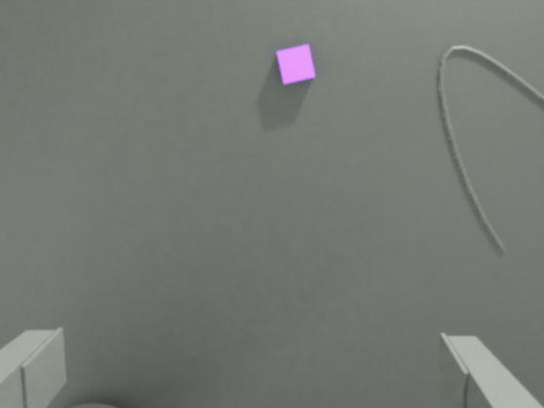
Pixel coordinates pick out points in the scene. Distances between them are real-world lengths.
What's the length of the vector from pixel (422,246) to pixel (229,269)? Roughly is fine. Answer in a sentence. I'd say 0.14 m.
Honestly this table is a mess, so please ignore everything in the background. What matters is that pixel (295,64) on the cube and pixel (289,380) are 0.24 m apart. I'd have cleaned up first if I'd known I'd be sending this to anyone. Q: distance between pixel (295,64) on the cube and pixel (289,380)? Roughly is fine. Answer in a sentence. I get 0.24 m.
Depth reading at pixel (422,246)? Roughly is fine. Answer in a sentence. The camera is 0.43 m from pixel (422,246).
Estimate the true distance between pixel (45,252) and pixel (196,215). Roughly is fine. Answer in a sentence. It comes to 0.12 m.
